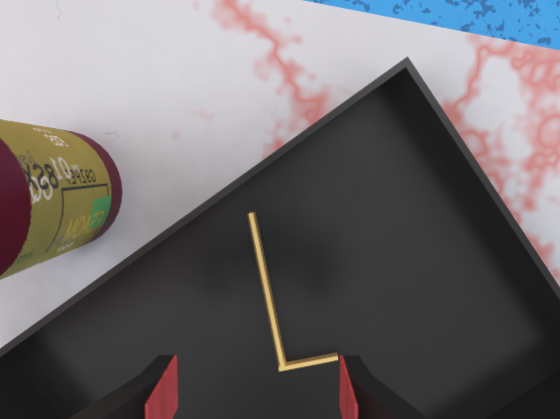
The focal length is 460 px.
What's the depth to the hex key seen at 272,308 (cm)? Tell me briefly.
Roughly 22.5 centimetres from the viewpoint.
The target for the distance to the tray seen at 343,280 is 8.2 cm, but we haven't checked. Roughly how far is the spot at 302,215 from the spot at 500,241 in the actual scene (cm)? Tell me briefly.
Looks like 9.6 centimetres.
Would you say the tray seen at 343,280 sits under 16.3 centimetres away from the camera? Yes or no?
No.
